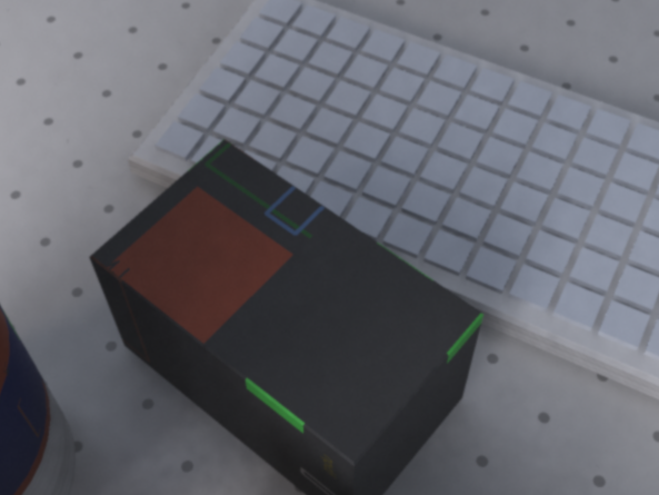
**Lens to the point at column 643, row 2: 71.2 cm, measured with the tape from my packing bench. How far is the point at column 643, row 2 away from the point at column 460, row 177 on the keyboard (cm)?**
I get 23.3 centimeters.

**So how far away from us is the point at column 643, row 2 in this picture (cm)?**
It's 71.2 centimeters, as stated.

